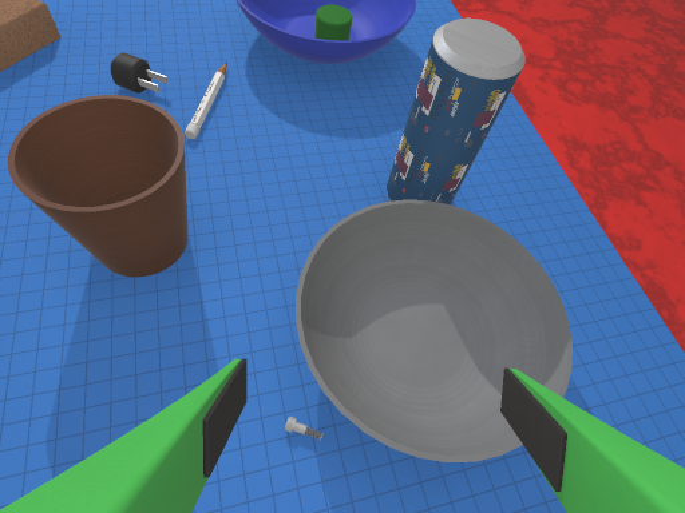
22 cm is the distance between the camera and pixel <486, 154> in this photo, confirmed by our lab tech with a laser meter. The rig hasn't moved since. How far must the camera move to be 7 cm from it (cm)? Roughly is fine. That comes to 15 cm.
